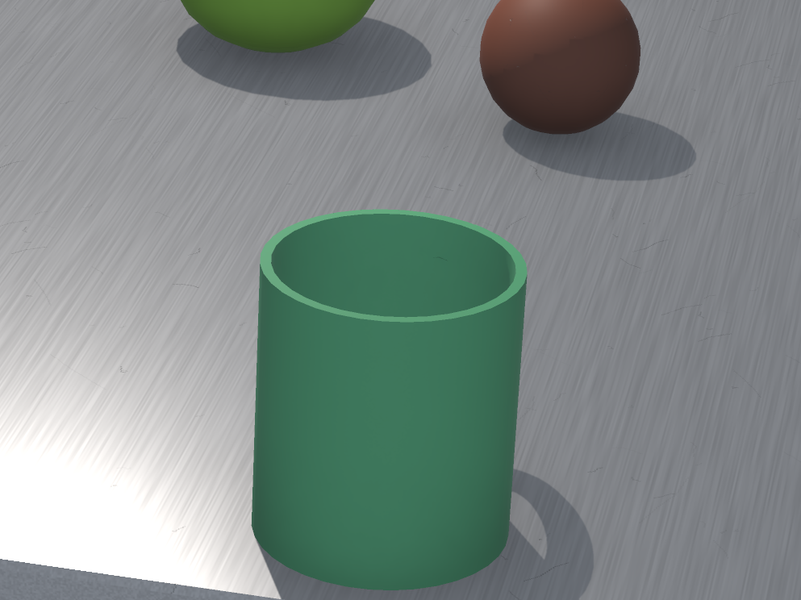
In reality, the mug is 70 mm wide.
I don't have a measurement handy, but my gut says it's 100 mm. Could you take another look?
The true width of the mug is 70 mm.
